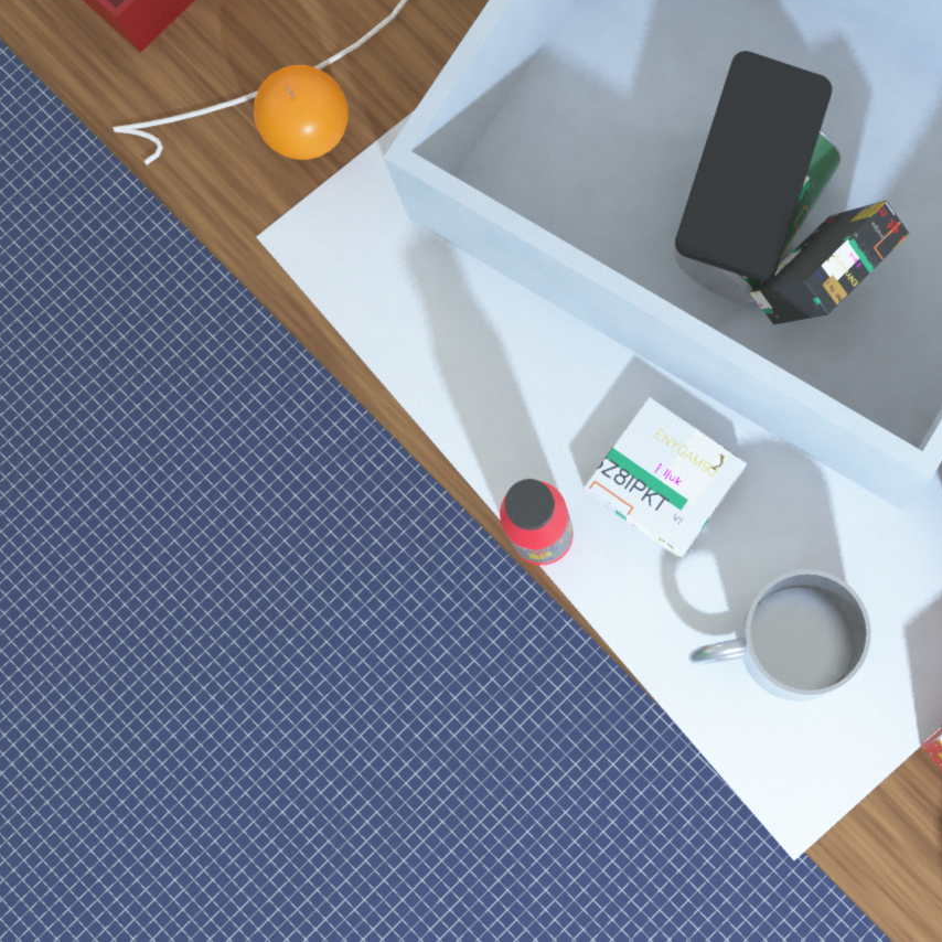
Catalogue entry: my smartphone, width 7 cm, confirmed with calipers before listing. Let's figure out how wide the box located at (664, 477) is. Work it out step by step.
Distance: about 116.1 cm
Opposite edges: (616, 442), (714, 511)
Size in the image = sqrt((714 - 616)^2 + (511 - 442)^2) = 120 px
Focal length: about 1740 px
Physical size = distance * size in the image / focal length = 116.1 * 120 / 1740 = 8.0 cm
